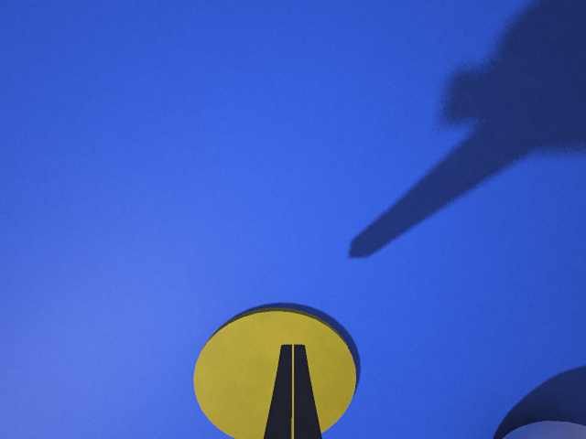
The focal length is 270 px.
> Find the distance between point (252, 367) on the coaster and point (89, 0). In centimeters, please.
20.5
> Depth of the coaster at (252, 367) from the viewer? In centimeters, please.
16.7
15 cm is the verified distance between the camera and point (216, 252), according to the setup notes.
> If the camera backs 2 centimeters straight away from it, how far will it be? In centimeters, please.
17
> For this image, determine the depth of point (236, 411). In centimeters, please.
17.1
